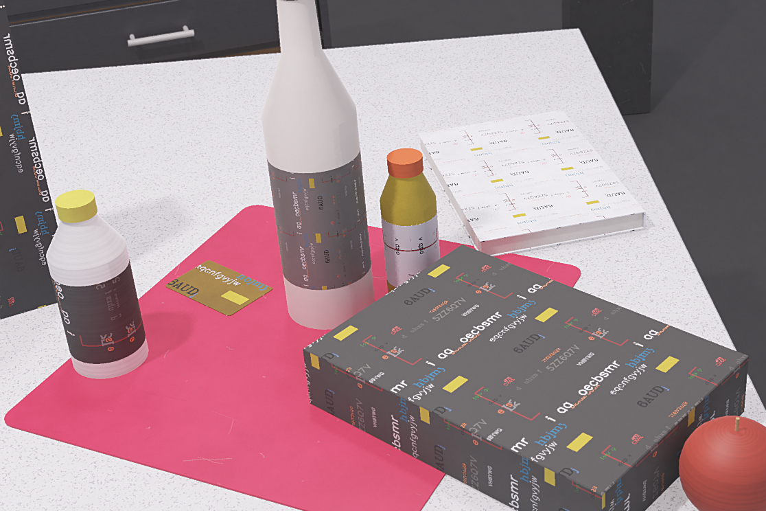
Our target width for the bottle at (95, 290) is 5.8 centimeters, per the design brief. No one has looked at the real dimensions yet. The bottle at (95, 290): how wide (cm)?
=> 6.1
